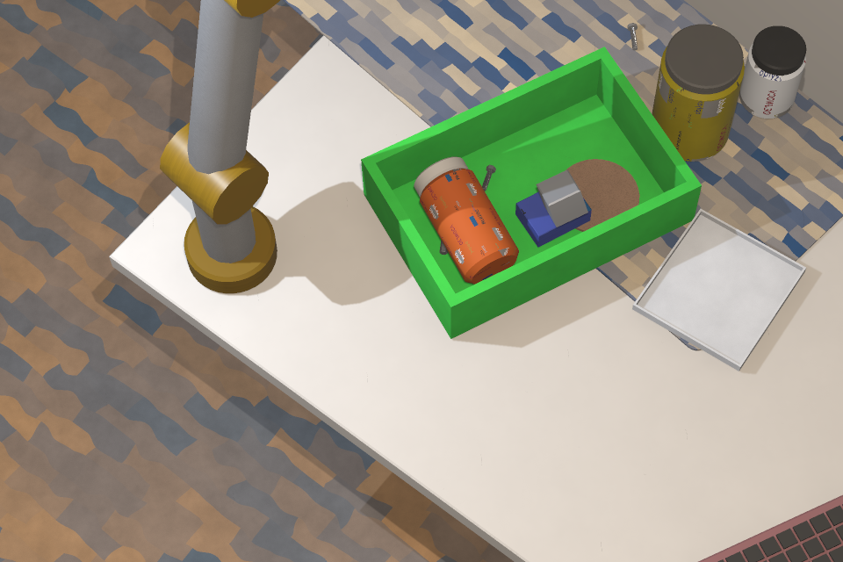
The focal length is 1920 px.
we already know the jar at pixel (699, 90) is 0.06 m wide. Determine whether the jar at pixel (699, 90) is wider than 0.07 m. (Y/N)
N
